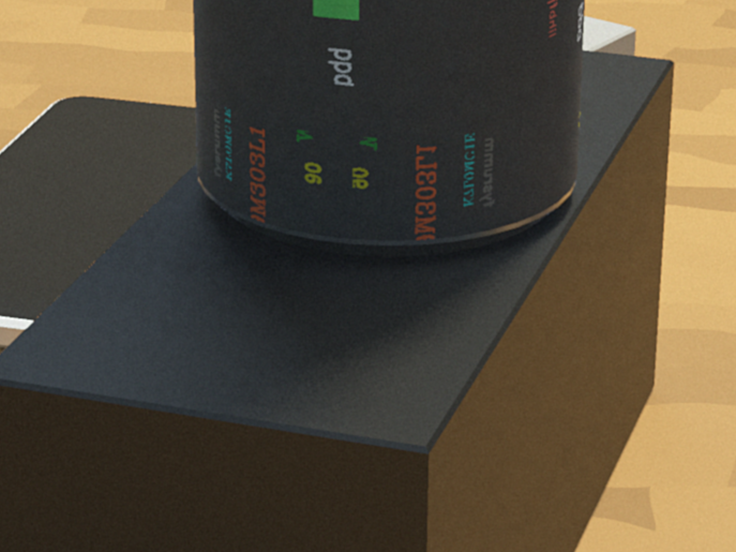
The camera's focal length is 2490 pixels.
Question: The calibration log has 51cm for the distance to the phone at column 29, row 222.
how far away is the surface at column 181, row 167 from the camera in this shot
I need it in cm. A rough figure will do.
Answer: About 54cm.

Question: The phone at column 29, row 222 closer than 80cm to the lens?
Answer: Yes.

